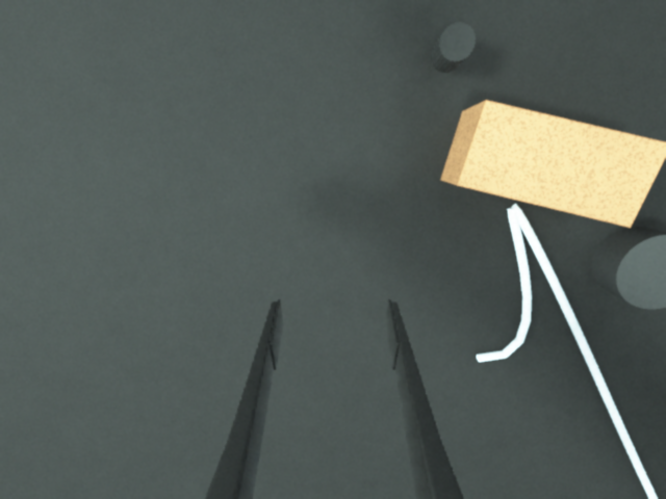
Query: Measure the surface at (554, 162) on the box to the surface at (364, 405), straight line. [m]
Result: 0.248 meters.
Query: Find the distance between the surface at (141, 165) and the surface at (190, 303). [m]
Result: 0.123 meters.
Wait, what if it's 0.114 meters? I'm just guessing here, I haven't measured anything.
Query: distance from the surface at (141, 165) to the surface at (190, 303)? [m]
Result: 0.123 meters.
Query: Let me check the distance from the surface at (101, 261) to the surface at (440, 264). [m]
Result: 0.293 meters.
